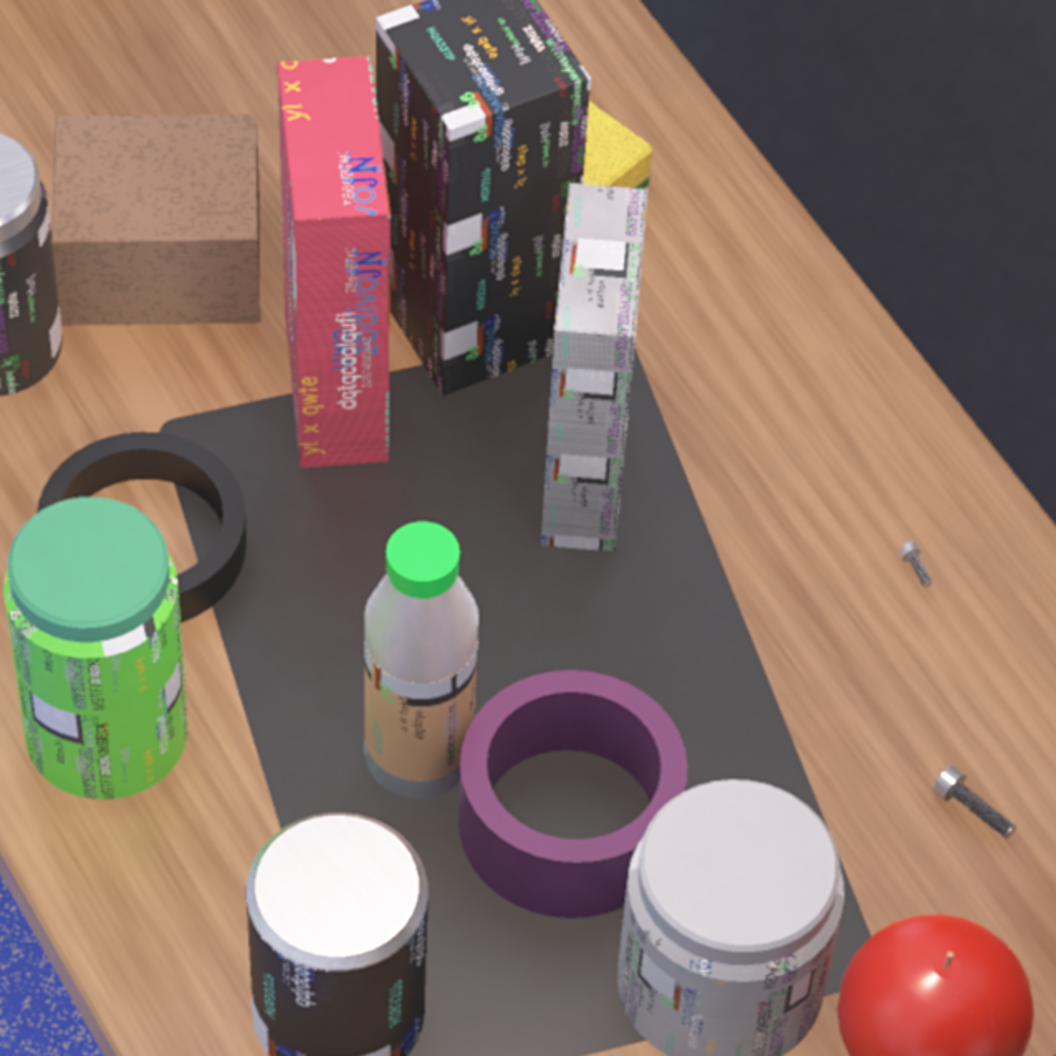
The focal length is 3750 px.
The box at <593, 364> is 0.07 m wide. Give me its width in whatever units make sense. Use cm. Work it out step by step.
Physical span ≈ 7.0 cm (as stated)
So the width is 7.0 cm.
